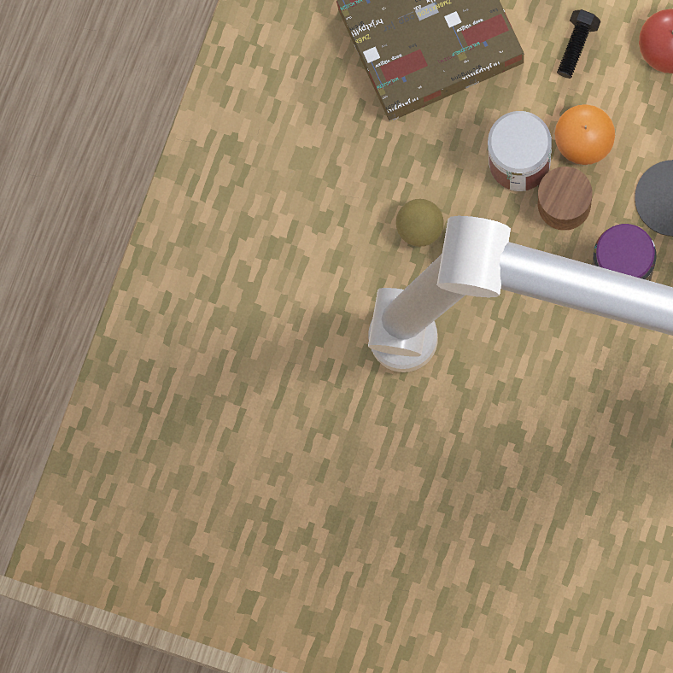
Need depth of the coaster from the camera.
approximately 3.37 metres
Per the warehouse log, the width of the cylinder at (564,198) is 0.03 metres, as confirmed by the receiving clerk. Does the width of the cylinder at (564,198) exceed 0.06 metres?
nope
